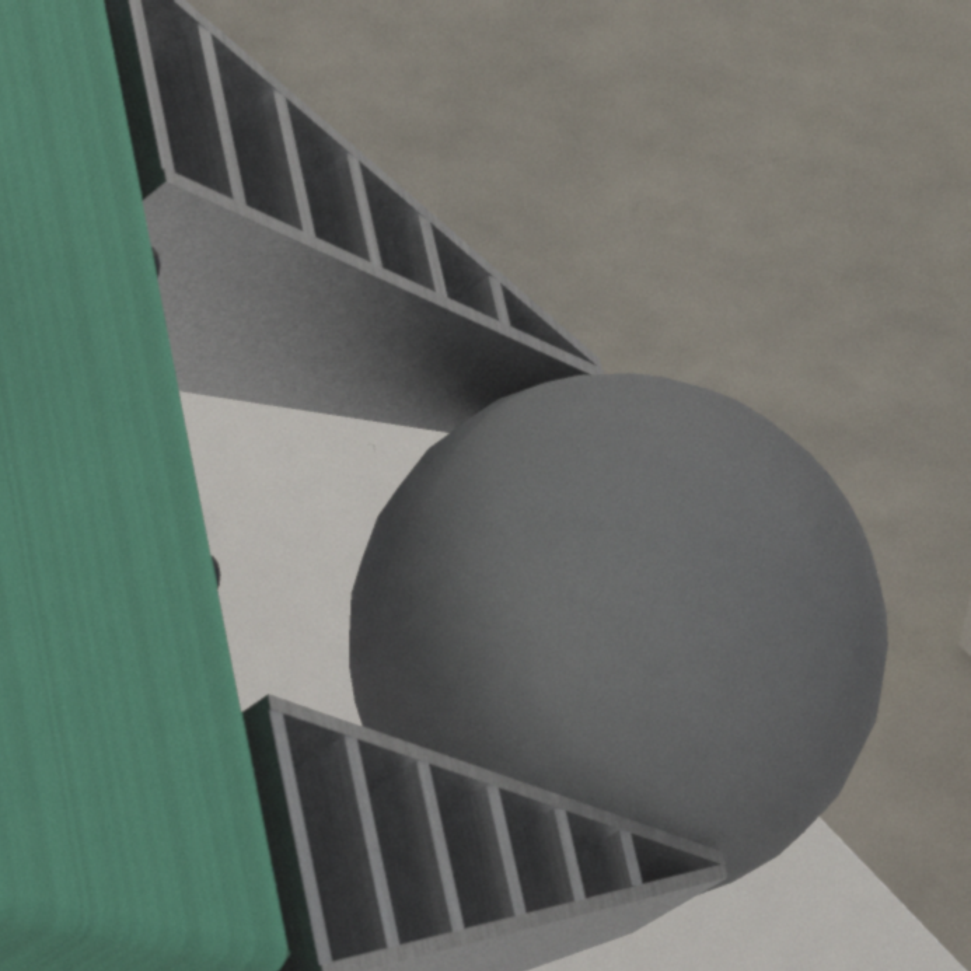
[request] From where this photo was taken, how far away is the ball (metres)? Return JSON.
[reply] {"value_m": 0.452}
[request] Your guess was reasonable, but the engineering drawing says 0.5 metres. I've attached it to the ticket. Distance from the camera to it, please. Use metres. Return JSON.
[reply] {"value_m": 0.5}
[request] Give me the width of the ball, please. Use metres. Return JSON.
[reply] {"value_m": 0.061}
